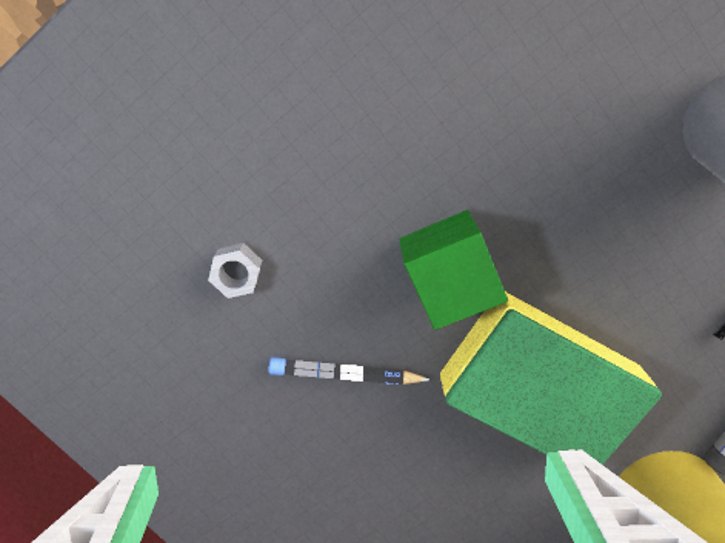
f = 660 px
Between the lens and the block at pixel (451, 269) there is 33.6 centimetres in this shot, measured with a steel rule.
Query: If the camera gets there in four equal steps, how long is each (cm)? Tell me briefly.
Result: That would be 8.4 centimetres.
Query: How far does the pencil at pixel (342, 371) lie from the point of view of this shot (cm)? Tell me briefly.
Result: The camera sees the pencil at pixel (342, 371) at a depth of 39.3 centimetres.
